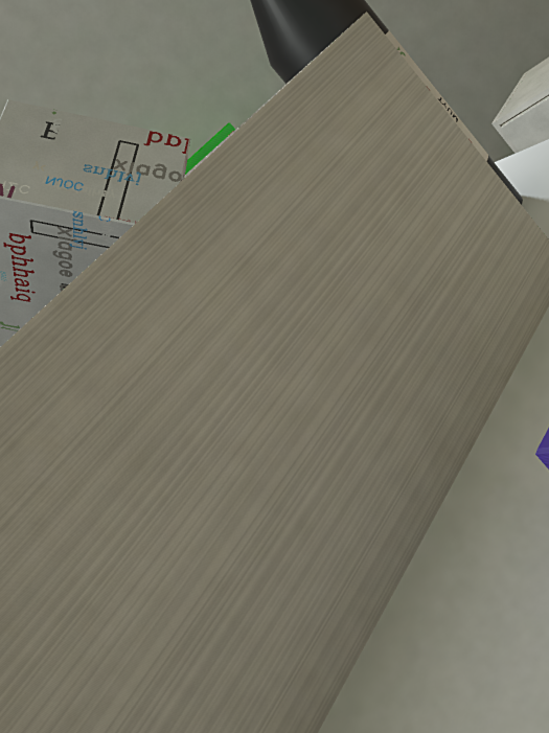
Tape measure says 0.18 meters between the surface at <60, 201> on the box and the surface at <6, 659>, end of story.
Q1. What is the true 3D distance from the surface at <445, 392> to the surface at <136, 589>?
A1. 0.131 meters

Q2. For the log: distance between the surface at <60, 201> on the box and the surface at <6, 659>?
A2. 0.18 meters

